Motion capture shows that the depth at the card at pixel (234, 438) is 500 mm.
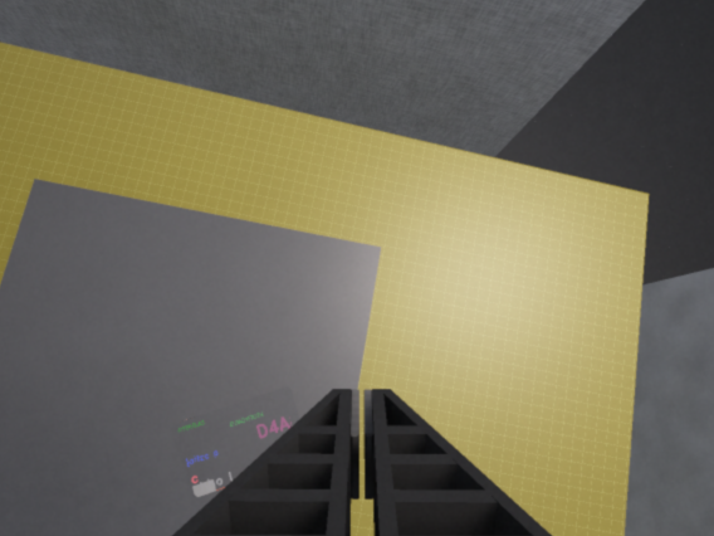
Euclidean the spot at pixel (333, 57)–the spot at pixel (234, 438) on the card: 764 mm
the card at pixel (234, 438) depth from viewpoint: 500 mm
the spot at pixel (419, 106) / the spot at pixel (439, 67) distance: 150 mm
